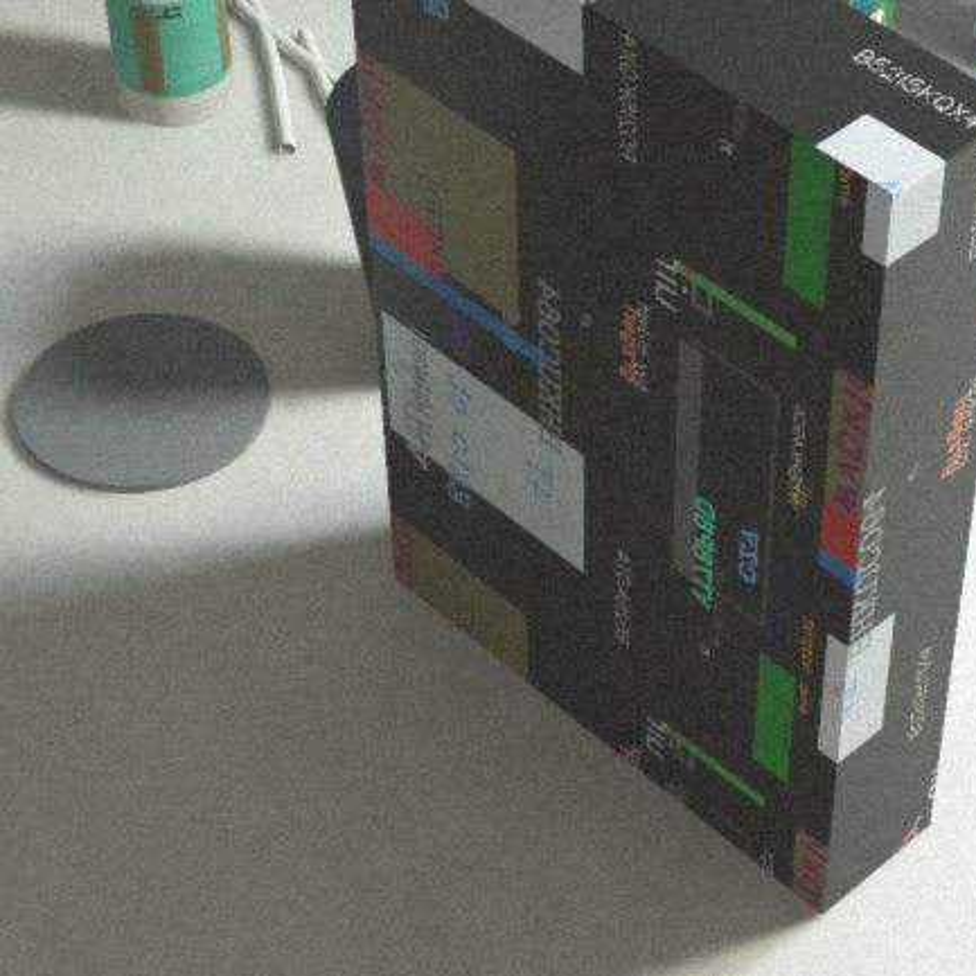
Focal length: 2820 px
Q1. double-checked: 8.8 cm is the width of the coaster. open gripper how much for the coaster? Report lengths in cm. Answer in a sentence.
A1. The width of the coaster is 8.8 cm.

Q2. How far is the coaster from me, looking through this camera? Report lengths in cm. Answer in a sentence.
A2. The depth of the coaster is 98.3 cm.

